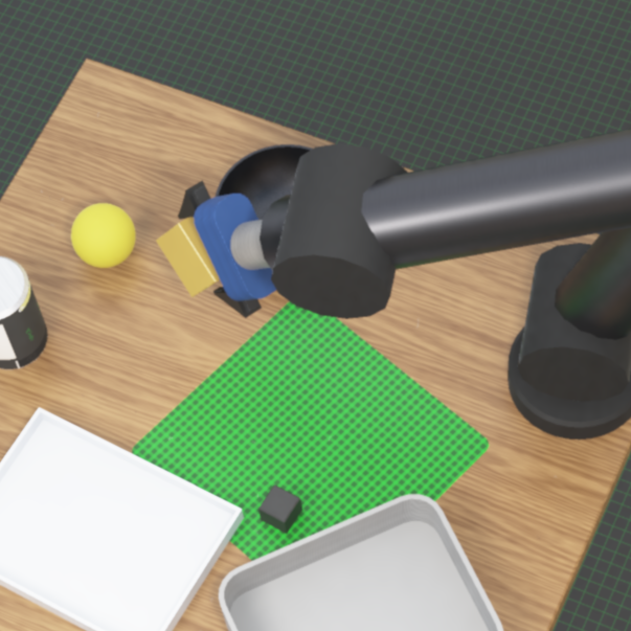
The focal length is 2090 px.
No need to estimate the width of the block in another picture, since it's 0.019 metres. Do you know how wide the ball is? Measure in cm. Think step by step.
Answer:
Depth ≈ 215.0 cm
Edge pixels: (80, 213), (125, 258)
Apparent size = √((125 − 80)² + (258 − 213)²) = 64 px
Real size = depth × apparent size / focal length = 215.0 × 64 / 2090 = 6.6 cm
